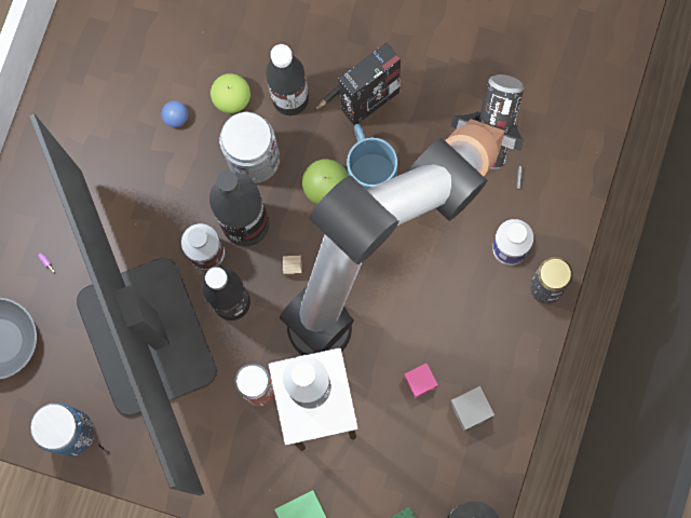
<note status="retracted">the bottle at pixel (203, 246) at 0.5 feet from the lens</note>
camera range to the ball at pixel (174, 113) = 8.2 feet
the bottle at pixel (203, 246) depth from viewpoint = 7.8 feet
